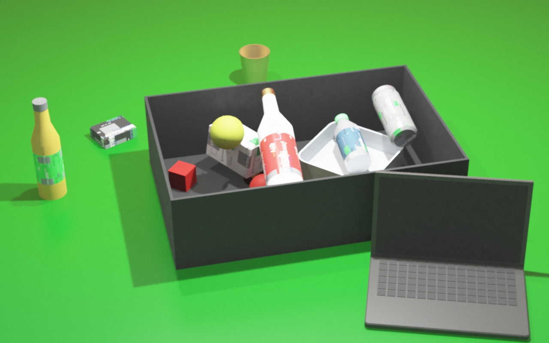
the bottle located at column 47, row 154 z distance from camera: 2.35 metres
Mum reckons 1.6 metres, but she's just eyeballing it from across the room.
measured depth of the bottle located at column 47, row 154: 2.35 metres
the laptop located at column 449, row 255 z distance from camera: 2.21 metres
